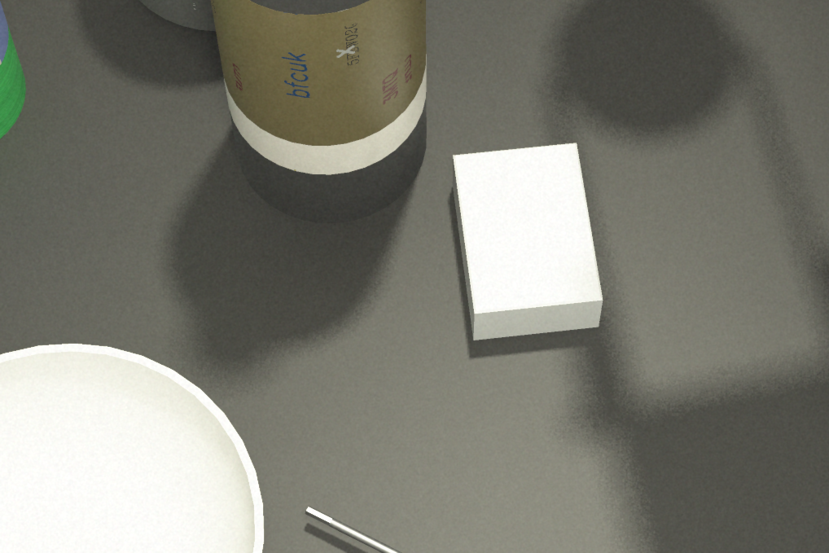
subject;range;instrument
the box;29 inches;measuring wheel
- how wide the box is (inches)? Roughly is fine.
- 2 inches
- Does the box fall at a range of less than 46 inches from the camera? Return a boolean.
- True
